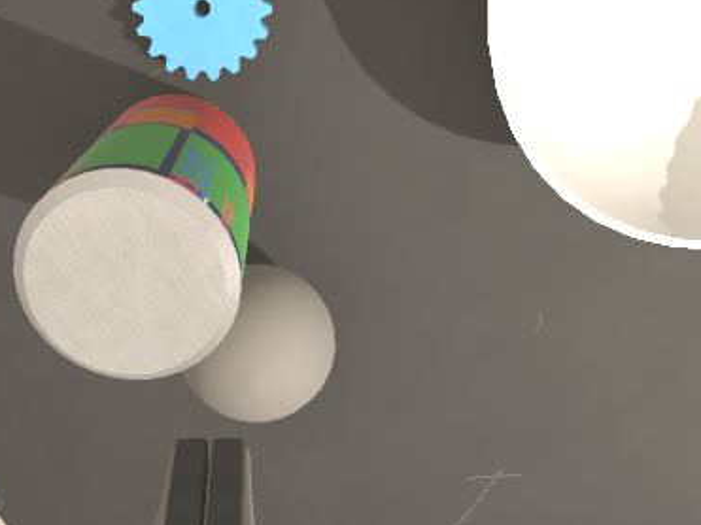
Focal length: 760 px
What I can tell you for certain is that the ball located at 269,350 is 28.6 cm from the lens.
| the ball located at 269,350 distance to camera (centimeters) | 28.6 |
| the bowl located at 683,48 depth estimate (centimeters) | 31.8 |
